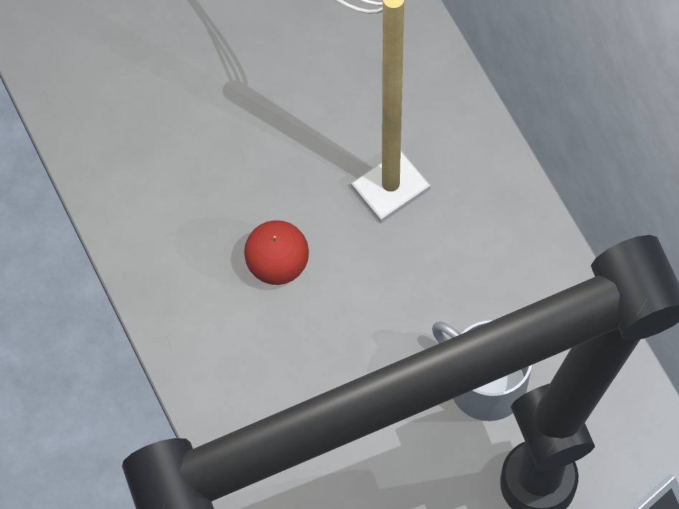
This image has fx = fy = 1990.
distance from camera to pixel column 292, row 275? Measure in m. approx. 2.21 metres
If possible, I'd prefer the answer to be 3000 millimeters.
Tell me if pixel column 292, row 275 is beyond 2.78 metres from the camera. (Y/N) N
